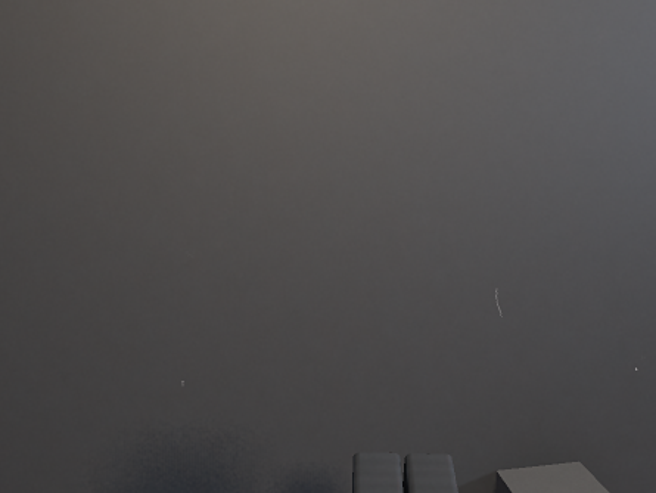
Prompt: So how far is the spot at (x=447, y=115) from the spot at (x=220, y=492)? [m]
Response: 0.136 meters

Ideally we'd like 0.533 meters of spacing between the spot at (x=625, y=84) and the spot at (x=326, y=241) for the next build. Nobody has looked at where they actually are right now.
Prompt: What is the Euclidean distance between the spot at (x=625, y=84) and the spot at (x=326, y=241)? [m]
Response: 0.103 meters

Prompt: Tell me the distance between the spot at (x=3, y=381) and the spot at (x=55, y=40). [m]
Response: 0.096 meters

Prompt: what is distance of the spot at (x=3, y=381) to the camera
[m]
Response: 0.18 meters

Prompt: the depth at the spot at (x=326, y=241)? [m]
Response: 0.184 meters

